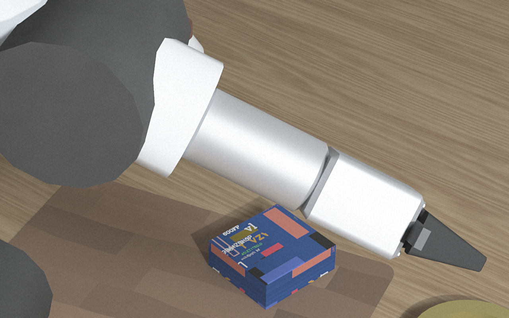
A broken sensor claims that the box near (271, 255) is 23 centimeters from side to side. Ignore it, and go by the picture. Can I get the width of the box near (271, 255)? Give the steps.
Distance from the camera ~ 117.6 cm
Endpoints: (228, 280), (314, 229)
Span in the image = sqrt((314 - 228)**2 + (280 - 229)**2) = 100 px
Focal length ~ 1380 px
Real span = distance from the camera * span in the image / focal length = 117.6 * 100 / 1380 = 8.5 cm
